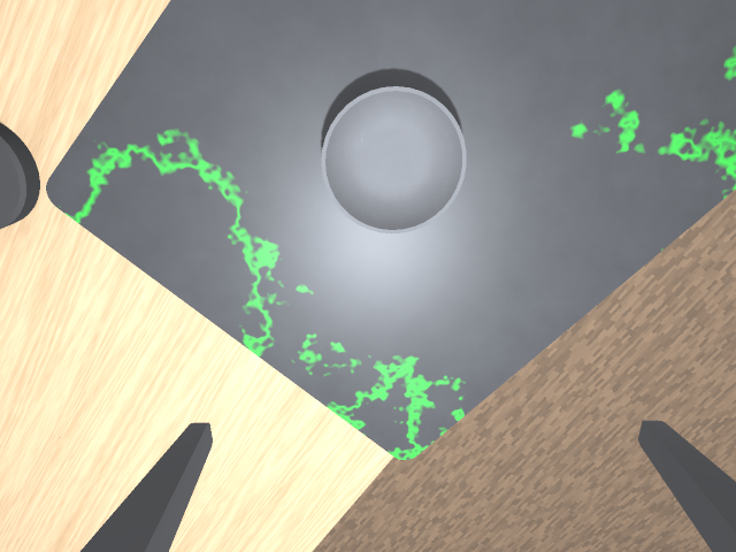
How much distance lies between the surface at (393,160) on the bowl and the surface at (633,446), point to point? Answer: ~1530 mm
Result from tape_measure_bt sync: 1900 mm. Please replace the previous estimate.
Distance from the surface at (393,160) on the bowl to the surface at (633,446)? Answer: The answer is 1900 mm.
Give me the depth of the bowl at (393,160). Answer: Depth: 482 mm.
